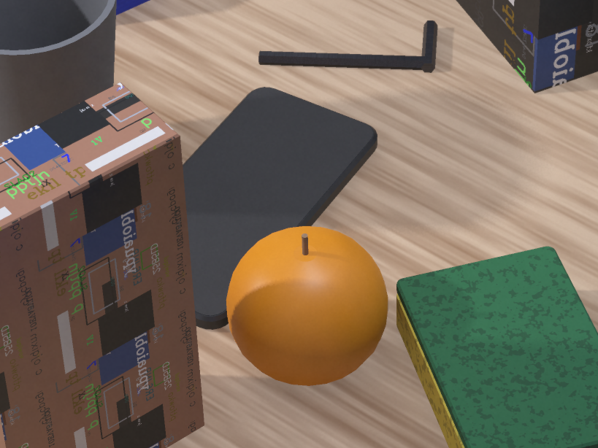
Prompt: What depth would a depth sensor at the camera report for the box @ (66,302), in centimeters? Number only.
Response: 85.7

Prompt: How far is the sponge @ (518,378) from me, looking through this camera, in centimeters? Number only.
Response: 93.5

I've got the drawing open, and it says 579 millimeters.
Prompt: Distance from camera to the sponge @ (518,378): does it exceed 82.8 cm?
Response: no

